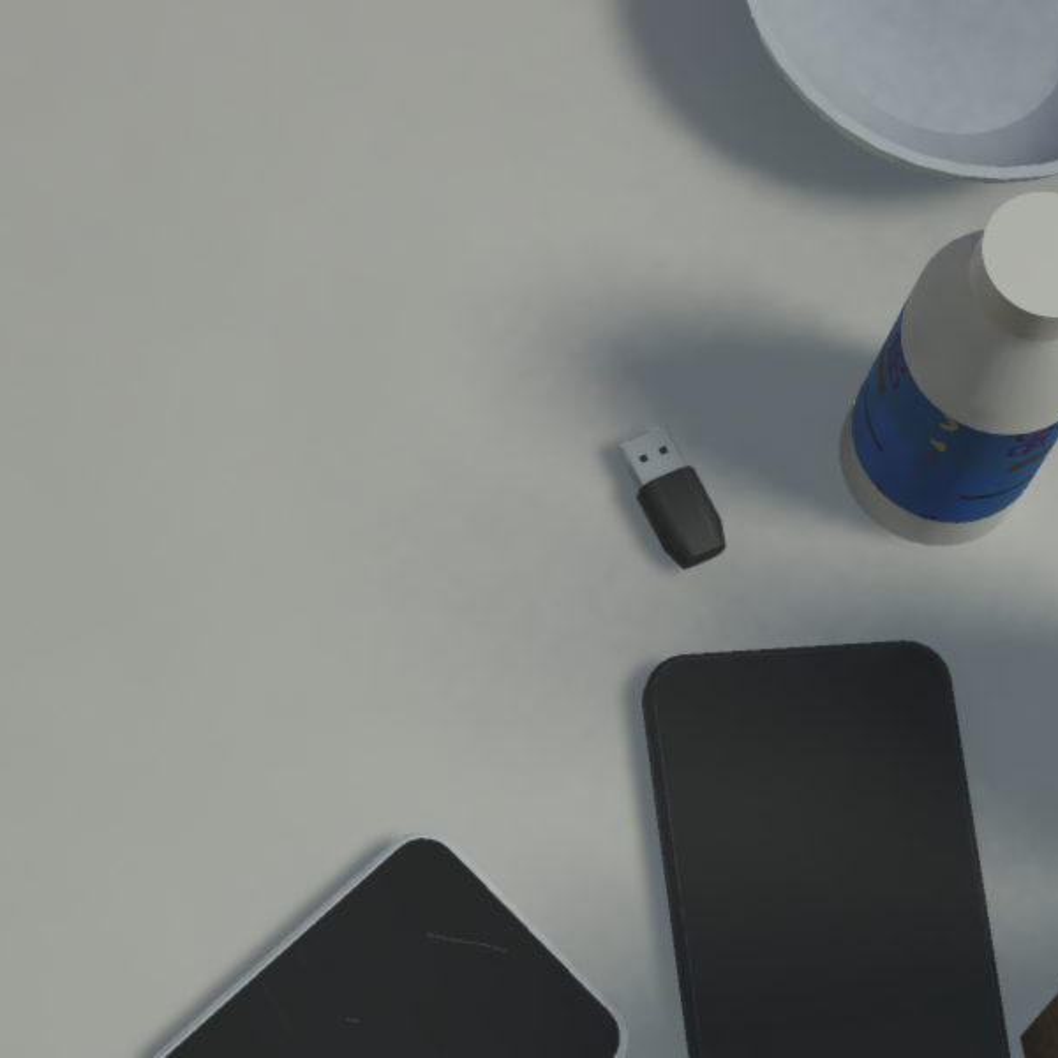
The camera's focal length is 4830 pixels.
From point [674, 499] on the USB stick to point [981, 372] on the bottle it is 0.096 m.
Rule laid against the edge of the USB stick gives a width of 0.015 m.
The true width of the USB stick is 0.015 m.
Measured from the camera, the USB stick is 1.135 m away.
